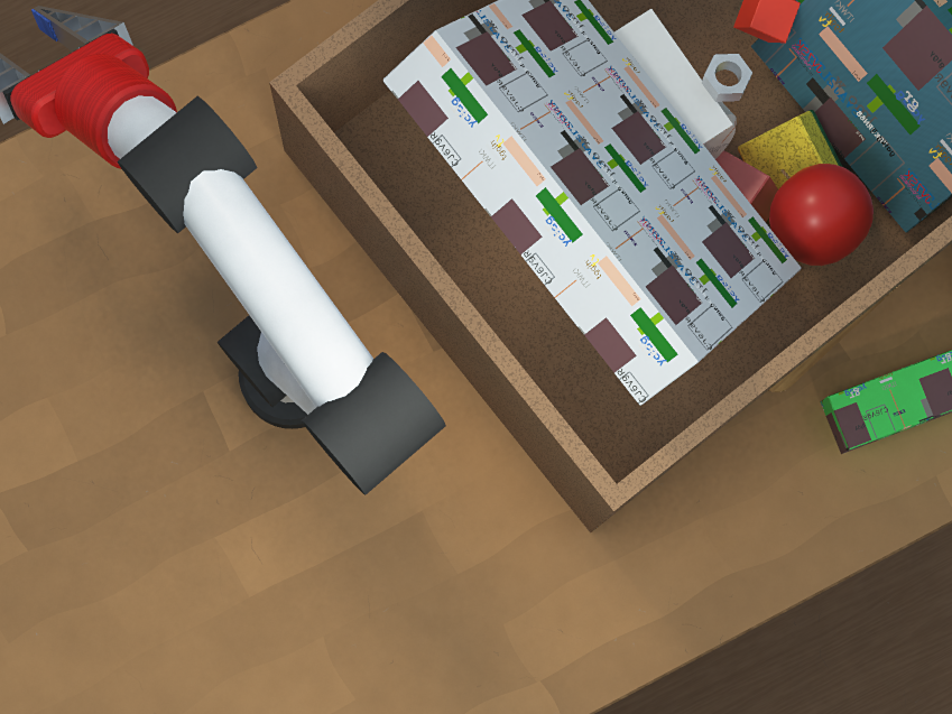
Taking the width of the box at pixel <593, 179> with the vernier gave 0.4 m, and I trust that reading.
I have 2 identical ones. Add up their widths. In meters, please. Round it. It works out to 0.8 m.
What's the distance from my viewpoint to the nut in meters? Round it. The camera is 2.5 m from the nut.
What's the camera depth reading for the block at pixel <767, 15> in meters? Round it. The depth is 2.6 m.
